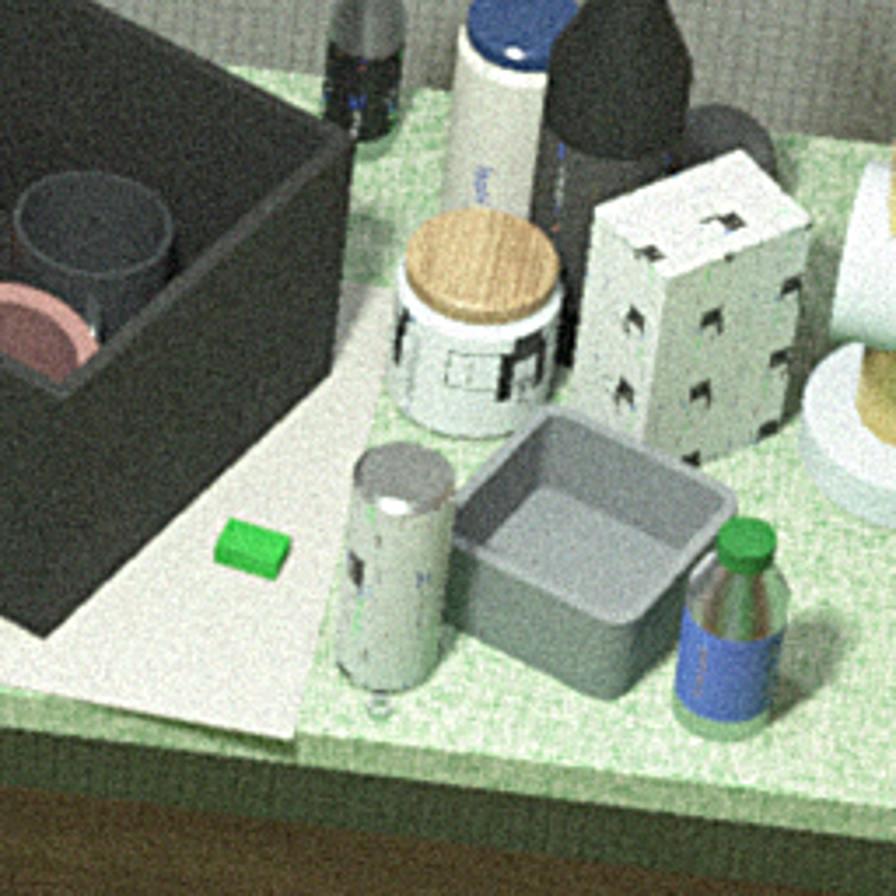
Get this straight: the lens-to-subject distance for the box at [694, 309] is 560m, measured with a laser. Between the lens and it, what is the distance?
That 560m doesn't fit this picture. I'd estimate 4.09m.
